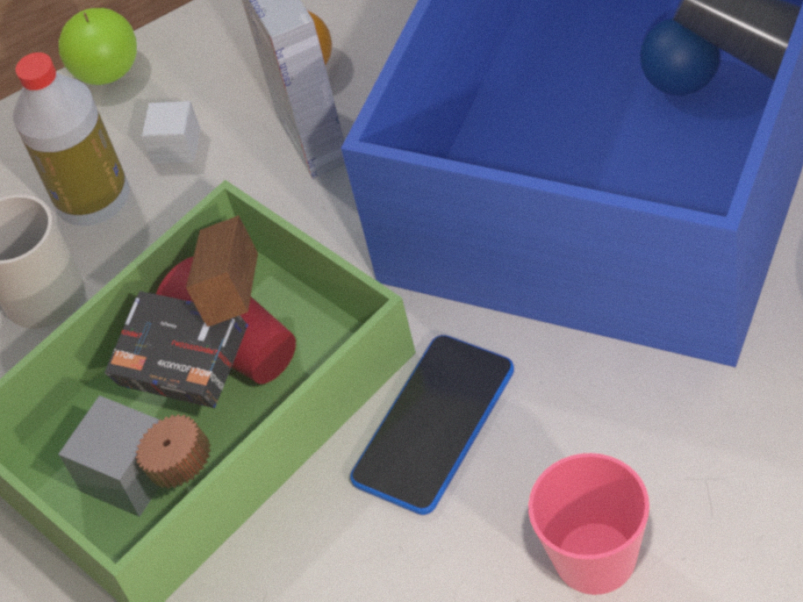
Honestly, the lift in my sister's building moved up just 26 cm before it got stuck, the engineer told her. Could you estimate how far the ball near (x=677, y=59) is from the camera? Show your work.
Actual size ≈ 6.5 cm
Edge pixels: (644, 40), (709, 82)
Size in pixels = √((709 − 644)² + (82 − 40)²) = 77 px
Focal length ≈ 1760 px
Distance from the camera = focal length × actual size ÷ size in pixels = 1760 × 6.5 ÷ 77 = 148.6 cm
